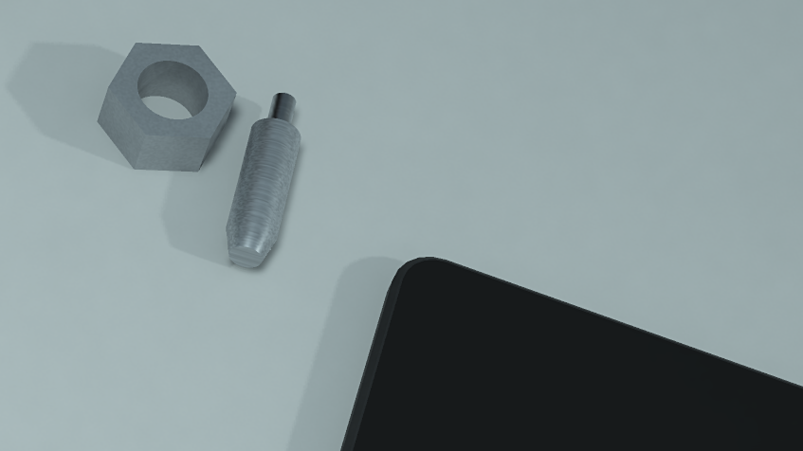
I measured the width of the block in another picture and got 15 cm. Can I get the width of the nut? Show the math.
Depth ≈ 80.5 cm
Edge pixels: (114, 77), (217, 137)
Span in pixels = sqrt((217 - 114)^2 + (137 - 77)^2) = 119 px
Focal length ≈ 3610 px
True span = depth * span in pixels / focal length = 80.5 * 119 / 3610 = 2.7 cm
